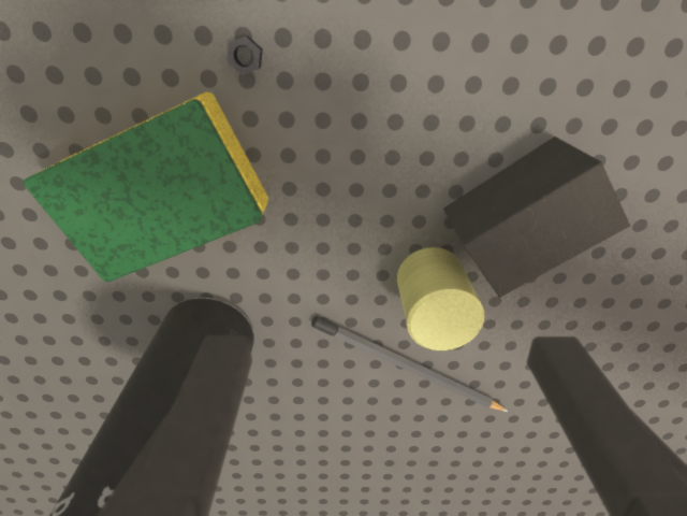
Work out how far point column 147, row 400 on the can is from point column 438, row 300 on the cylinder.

13 cm

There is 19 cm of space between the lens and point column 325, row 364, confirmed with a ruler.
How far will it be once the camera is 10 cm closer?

9 cm

